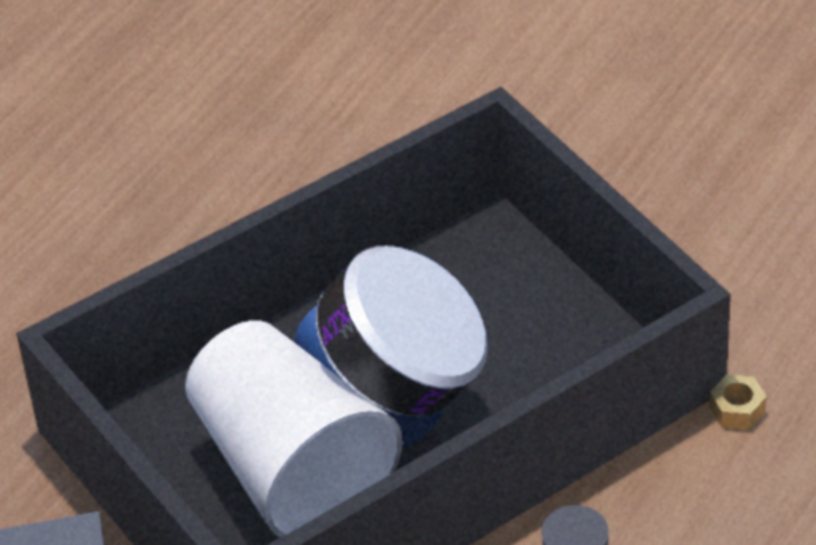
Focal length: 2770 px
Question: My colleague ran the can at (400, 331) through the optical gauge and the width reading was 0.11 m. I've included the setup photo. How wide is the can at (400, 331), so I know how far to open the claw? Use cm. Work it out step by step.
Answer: Physical size ~ 11.0 cm (as stated)
No estimate is needed, so the answer is 11.0 cm.
